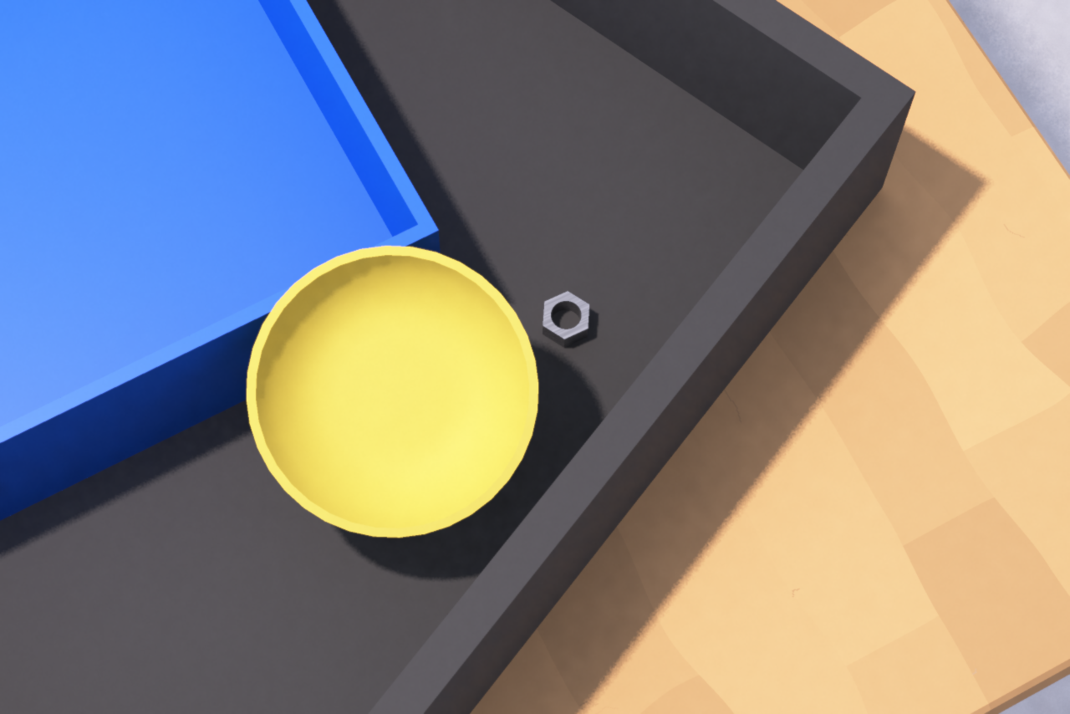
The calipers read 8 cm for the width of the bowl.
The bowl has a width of 8 cm.
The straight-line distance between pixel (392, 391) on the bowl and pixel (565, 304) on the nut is 7 cm.
